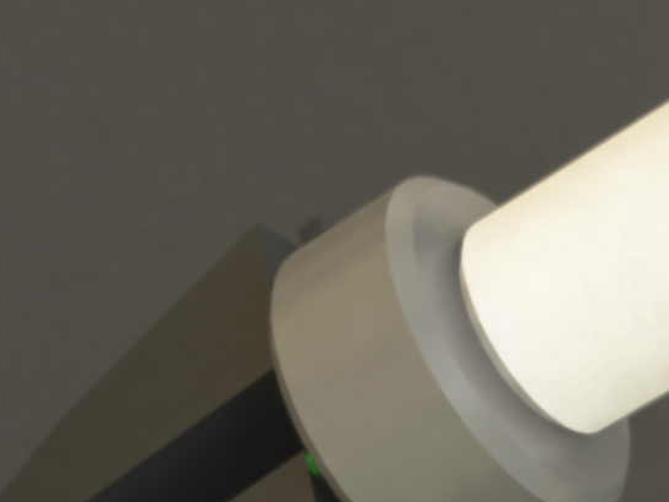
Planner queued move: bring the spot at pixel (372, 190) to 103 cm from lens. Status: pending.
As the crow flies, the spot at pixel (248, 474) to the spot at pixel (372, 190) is 25 cm.
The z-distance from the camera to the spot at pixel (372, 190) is 79 cm.
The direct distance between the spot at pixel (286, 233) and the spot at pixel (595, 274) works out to 30 cm.
